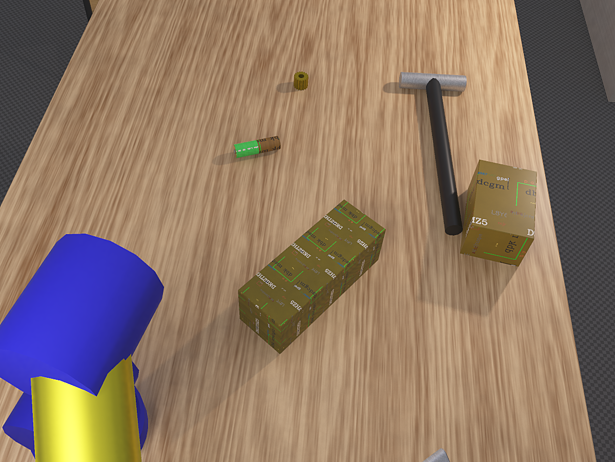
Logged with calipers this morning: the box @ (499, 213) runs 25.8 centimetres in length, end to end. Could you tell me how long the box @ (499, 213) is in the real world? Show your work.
Actual span = 25.8 cm (as stated)
Answer: 25.8 cm
